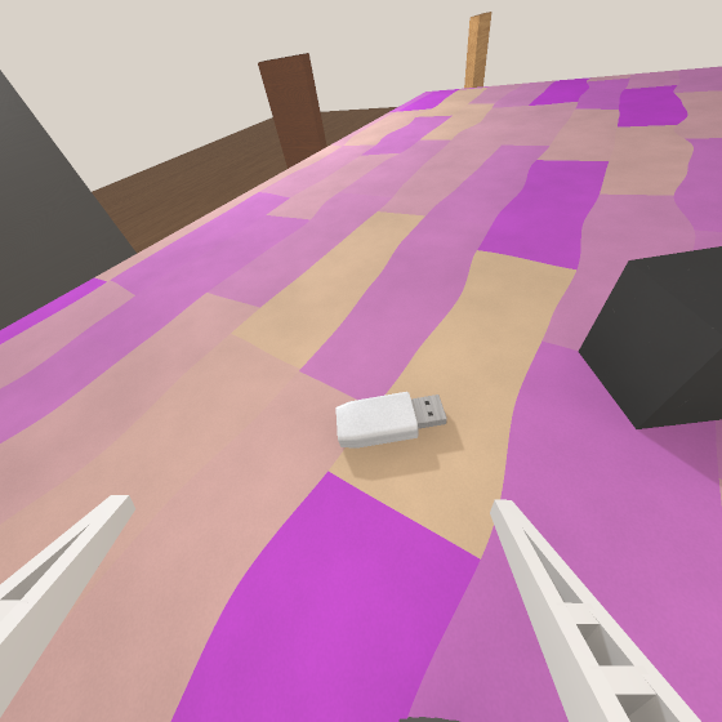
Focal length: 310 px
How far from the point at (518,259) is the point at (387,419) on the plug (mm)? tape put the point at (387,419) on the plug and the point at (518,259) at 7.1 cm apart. 71 mm
